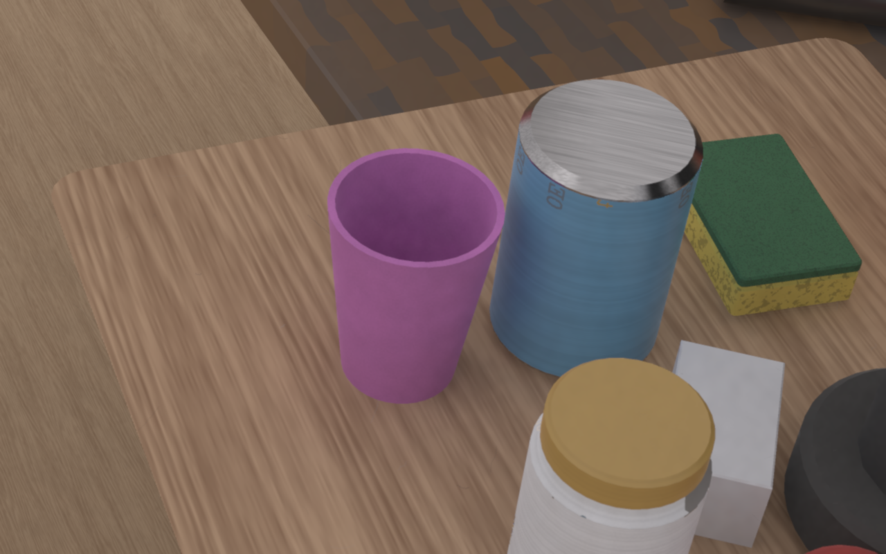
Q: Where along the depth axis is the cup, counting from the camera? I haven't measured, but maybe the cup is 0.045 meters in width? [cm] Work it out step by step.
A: True size ≈ 6.1 cm
Endpoints: (334, 282), (488, 268)
Size in pixels = √((488 − 334)² + (282 − 268)²) = 155 px
Focal length ≈ 1780 px
Distance = focal length × true size ÷ size in pixels = 1780 × 6.1 ÷ 155 = 70.1 cm
